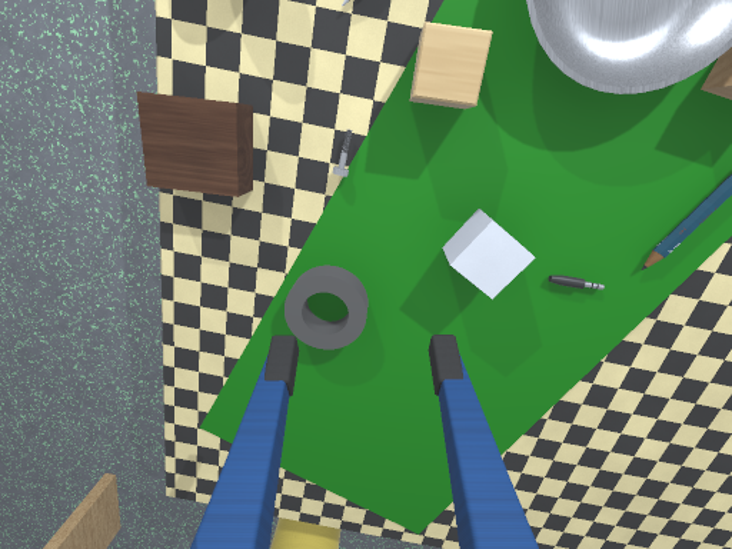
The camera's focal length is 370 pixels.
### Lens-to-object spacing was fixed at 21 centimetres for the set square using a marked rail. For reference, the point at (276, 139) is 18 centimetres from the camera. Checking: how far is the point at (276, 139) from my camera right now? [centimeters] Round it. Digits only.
18

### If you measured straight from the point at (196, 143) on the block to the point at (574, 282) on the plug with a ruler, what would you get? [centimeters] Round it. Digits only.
19

